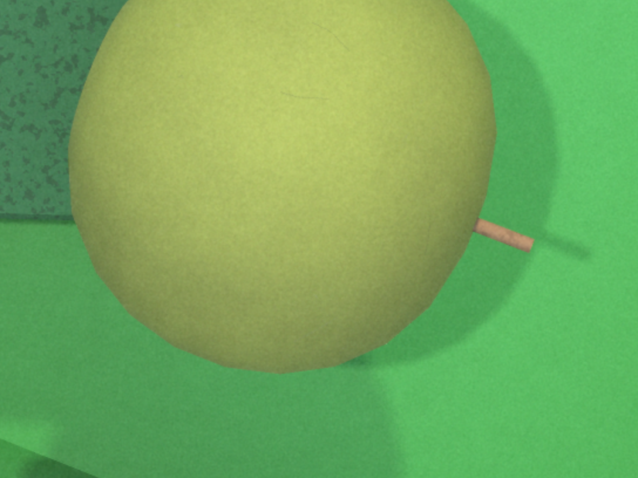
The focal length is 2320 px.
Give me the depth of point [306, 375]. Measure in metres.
The camera is separated from point [306, 375] by 0.469 meters.

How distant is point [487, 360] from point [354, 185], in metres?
The Euclidean distance from point [354, 185] to point [487, 360] measures 0.12 meters.

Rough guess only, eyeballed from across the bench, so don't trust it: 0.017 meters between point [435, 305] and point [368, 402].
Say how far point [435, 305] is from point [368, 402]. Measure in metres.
Taking depth into account, point [435, 305] and point [368, 402] are 0.024 meters apart.

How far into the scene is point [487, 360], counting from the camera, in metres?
In camera coordinates, point [487, 360] has a depth of 0.469 meters.

